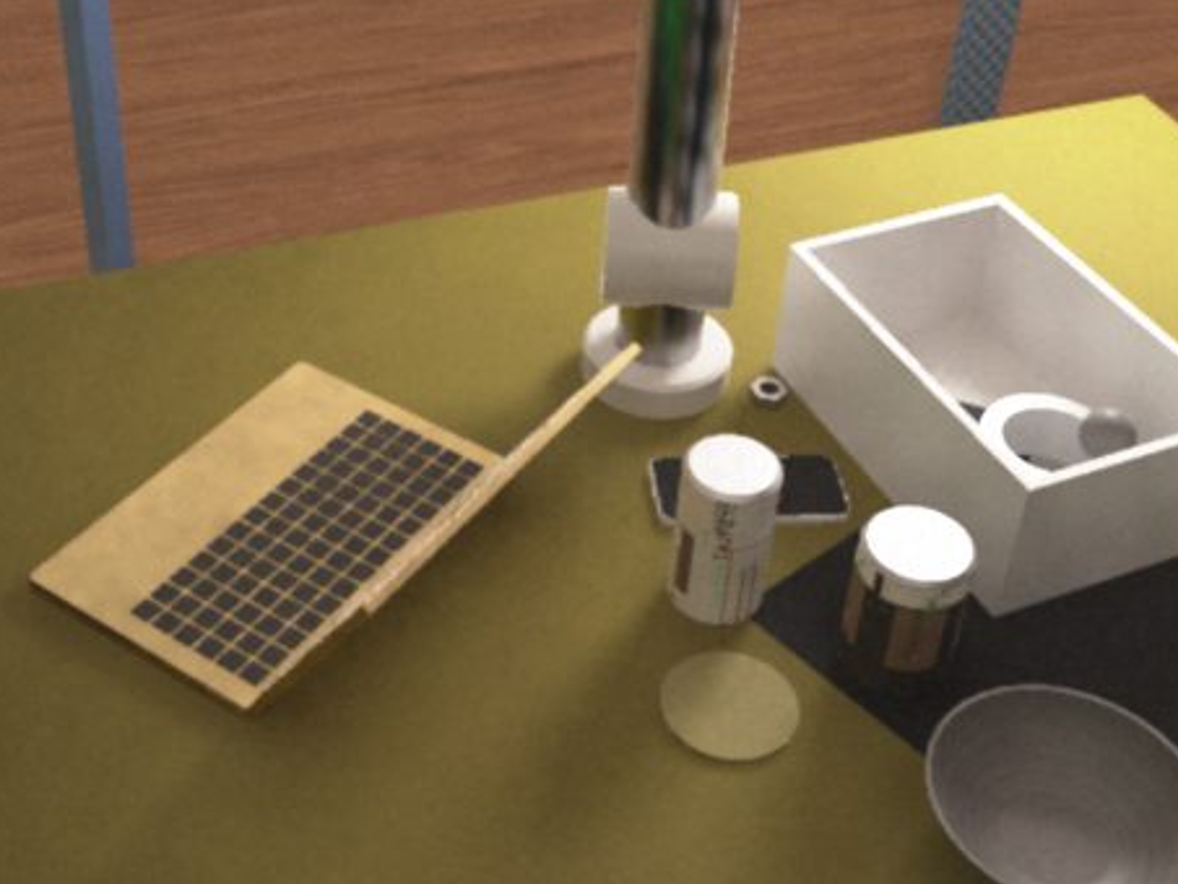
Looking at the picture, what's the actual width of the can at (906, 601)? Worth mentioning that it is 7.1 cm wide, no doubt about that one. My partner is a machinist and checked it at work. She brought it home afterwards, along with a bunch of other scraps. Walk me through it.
True size ≈ 7.1 cm (from the question)
Answer: 7.1 cm
